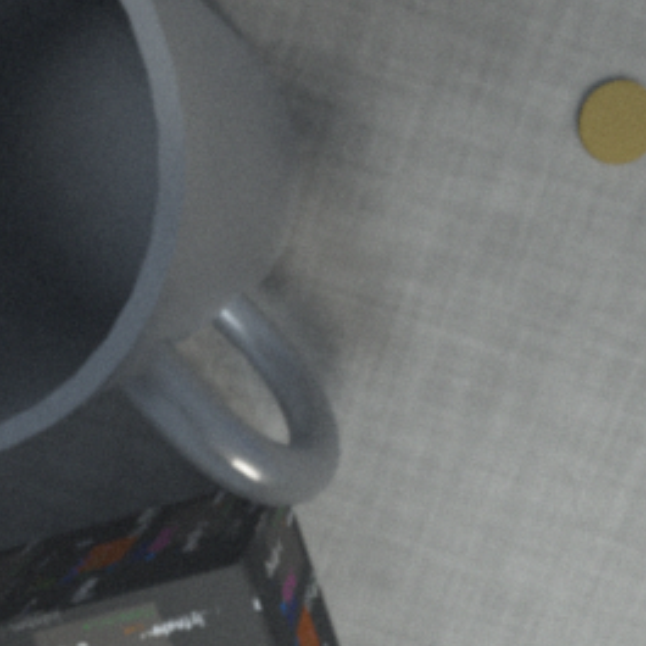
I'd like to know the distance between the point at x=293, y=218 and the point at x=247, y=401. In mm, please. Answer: Approx. 47 millimetres
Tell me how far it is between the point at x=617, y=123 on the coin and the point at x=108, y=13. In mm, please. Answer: Approx. 117 millimetres
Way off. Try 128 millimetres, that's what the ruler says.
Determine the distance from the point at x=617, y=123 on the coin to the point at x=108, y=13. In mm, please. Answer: 128 millimetres
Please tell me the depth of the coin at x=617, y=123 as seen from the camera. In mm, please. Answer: Approx. 210 millimetres
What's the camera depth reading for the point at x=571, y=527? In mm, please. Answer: Approx. 228 millimetres
